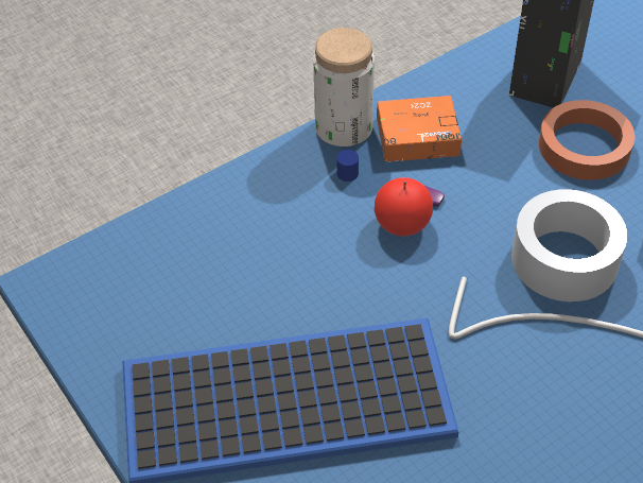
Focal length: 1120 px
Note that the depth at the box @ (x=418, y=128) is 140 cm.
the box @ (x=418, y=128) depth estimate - 140 cm
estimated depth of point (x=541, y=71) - 143 cm
